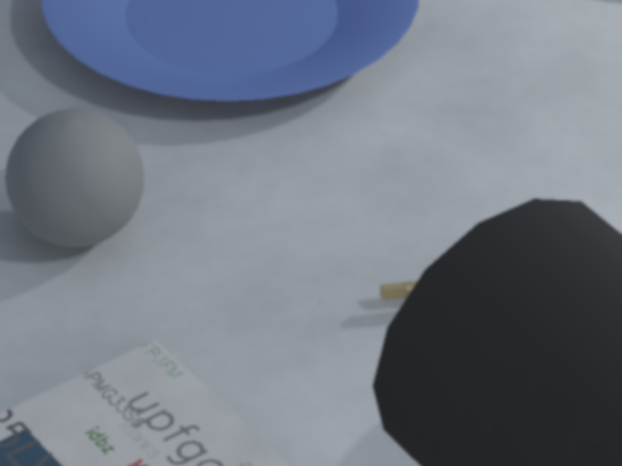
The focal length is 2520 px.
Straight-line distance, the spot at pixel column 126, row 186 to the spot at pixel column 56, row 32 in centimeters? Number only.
14.4

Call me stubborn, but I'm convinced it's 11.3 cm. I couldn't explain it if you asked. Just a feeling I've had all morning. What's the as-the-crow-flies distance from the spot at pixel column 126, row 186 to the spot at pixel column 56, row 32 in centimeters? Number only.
14.4

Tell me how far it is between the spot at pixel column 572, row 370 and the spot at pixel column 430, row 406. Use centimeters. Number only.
3

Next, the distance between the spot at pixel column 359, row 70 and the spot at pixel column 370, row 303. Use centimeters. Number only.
14

